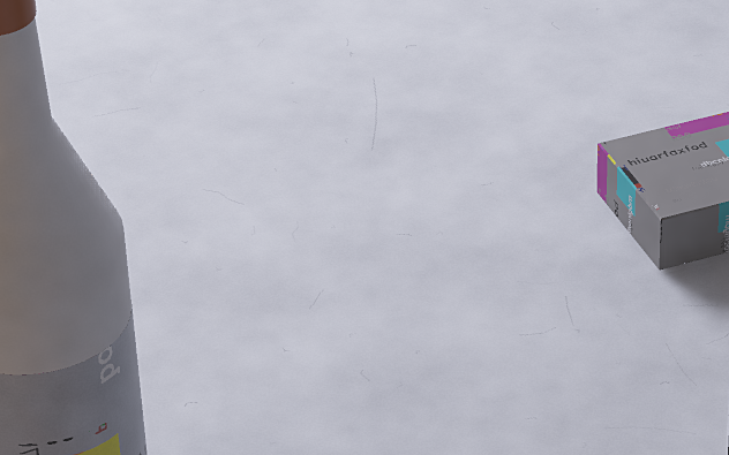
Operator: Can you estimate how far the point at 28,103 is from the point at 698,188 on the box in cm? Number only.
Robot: 43.6
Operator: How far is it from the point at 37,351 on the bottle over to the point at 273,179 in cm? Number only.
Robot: 38.7
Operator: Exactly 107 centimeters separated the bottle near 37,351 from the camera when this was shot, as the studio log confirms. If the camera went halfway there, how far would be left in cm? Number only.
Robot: 53.5
